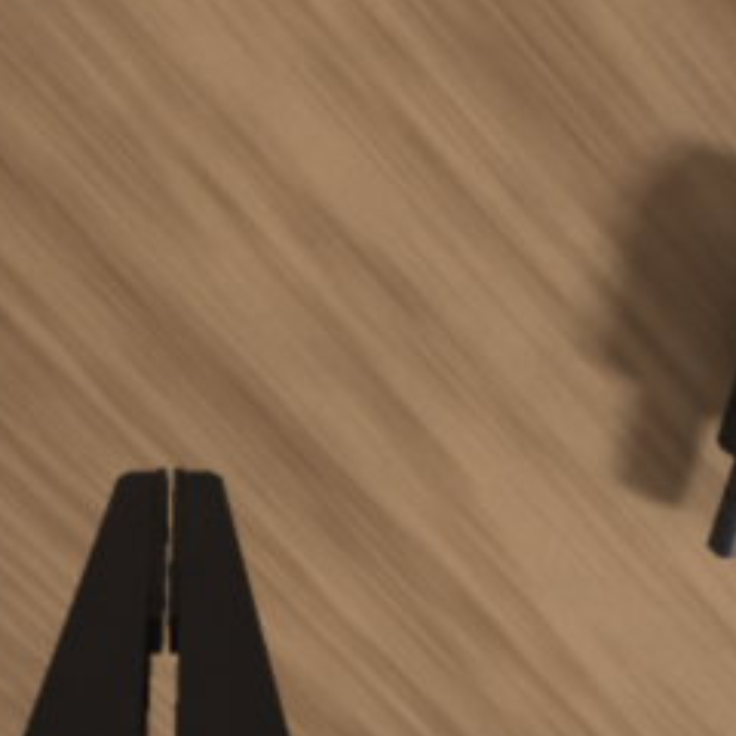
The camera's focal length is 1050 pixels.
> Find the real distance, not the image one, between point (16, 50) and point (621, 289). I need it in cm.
7.4
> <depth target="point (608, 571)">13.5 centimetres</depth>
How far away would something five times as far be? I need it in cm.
67.5
